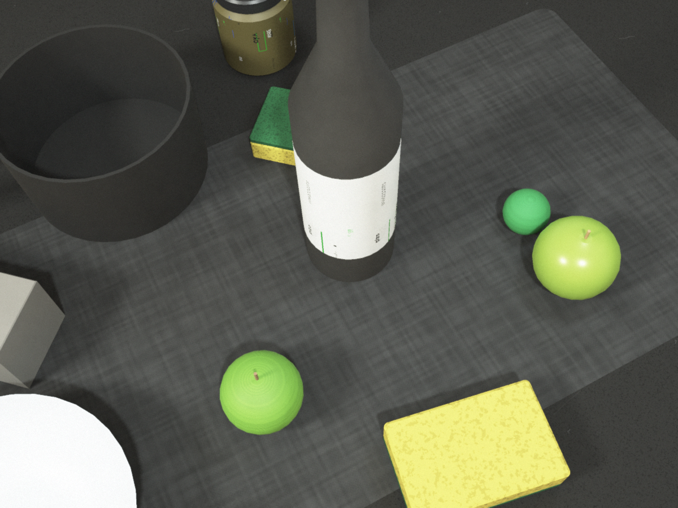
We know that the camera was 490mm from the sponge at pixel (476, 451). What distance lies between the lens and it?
490mm.
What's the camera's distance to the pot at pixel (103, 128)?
665mm.
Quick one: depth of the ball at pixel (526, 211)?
574mm.
